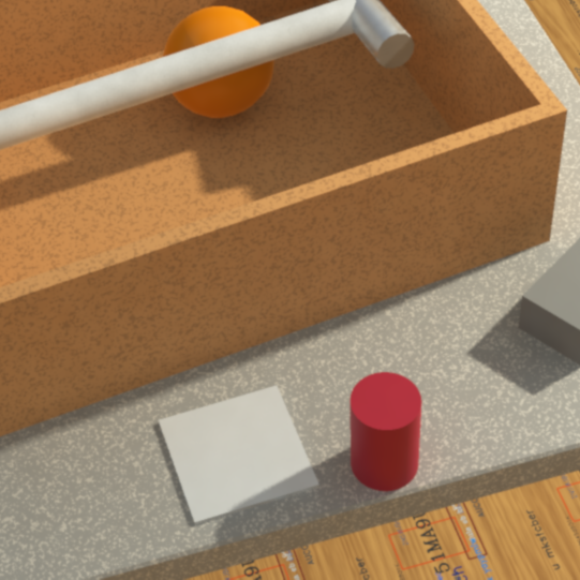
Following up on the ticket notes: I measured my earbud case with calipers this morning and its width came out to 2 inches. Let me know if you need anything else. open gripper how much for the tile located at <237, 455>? 3 inches.
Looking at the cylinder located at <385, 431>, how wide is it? 1.5 inches.
